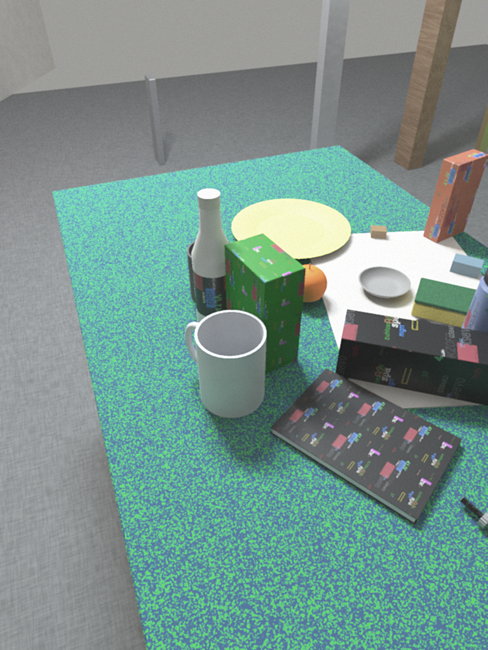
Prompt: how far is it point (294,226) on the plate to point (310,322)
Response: 0.305 metres

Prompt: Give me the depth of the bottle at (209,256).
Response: 0.681 metres

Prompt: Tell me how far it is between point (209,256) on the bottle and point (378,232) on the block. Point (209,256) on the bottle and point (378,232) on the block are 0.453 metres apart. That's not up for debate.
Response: 0.453 metres

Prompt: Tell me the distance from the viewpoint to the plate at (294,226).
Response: 1.028 metres

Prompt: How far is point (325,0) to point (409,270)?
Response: 1.903 metres

